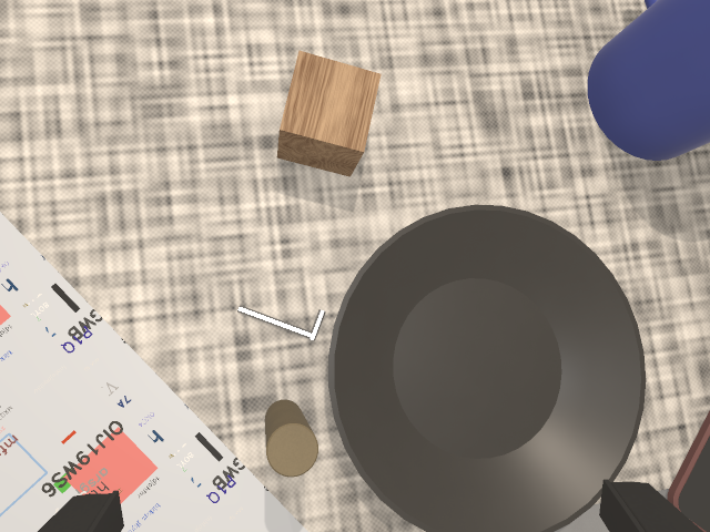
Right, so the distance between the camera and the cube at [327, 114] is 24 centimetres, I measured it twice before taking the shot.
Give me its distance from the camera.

24 centimetres

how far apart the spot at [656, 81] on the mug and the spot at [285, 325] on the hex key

21 centimetres

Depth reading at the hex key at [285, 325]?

26 centimetres

